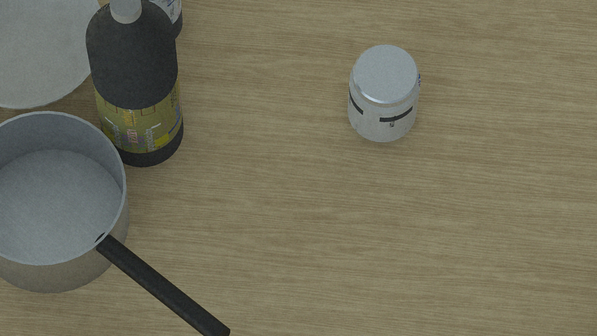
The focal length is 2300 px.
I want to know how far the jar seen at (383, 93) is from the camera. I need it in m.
2.38 m

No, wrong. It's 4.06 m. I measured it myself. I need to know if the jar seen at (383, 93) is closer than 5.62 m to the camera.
yes

